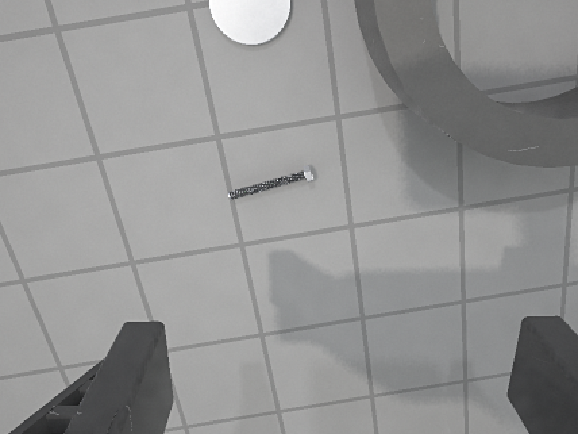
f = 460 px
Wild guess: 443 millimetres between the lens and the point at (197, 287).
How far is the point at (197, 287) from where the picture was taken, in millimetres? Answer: 156 millimetres
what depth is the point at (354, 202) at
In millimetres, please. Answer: 146 millimetres
